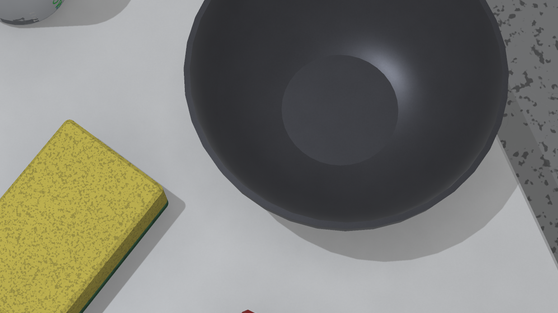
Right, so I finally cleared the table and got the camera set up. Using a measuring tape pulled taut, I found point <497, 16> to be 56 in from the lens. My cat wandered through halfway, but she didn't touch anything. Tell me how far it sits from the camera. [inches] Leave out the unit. 56
